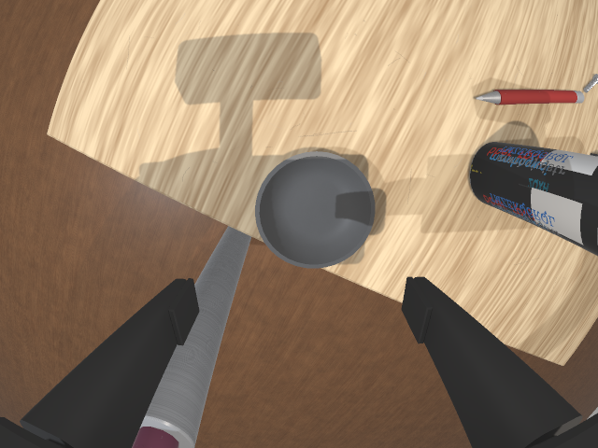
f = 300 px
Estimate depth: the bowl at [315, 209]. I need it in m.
0.214 m.
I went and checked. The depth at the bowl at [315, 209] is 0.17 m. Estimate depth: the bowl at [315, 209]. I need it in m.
0.17 m.
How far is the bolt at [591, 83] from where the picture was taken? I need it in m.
0.146 m.
